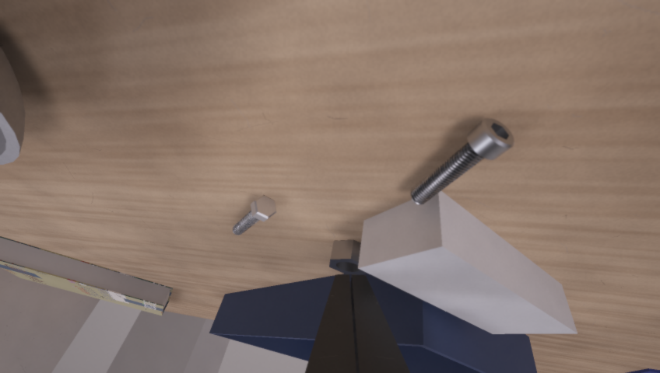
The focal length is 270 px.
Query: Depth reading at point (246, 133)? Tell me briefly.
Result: 8.8 cm or so.
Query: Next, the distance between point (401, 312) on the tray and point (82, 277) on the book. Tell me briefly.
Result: 33.6 cm or so.
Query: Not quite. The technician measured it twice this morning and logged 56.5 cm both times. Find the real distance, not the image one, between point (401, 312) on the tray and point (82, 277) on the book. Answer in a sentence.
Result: That's given as 56.5 cm.
